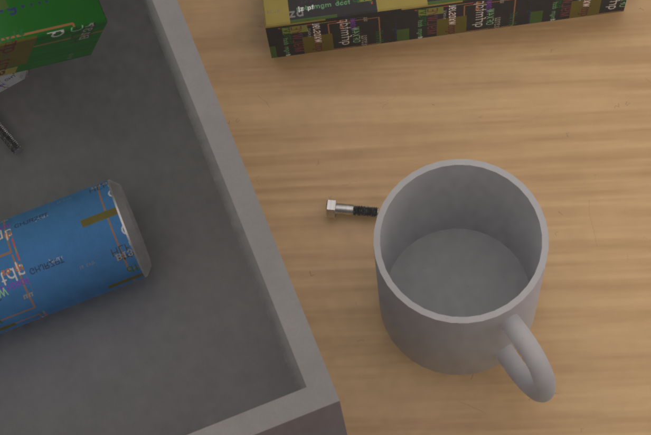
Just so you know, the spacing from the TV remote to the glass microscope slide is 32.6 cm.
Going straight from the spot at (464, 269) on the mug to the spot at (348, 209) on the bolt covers 6.8 cm.
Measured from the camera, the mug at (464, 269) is 79.2 cm away.
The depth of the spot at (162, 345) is 78.9 cm.
